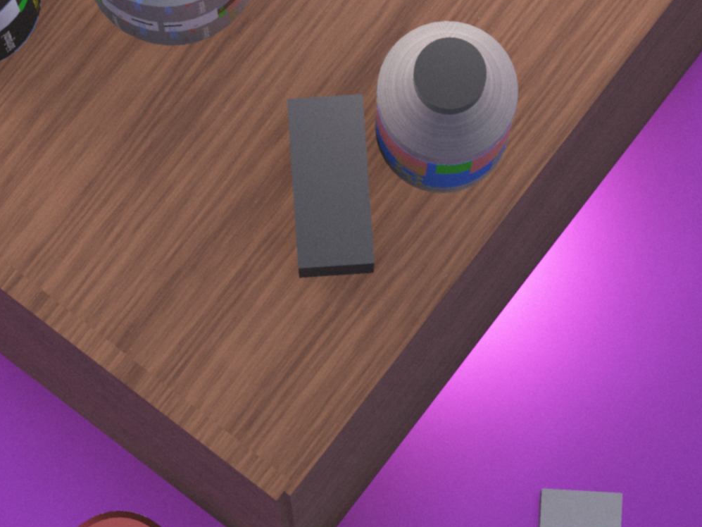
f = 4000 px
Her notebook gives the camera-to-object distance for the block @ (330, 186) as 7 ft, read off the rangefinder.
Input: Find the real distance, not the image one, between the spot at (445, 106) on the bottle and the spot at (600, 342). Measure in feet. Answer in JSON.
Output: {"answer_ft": 3}
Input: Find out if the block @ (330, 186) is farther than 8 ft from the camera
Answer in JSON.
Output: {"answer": false}
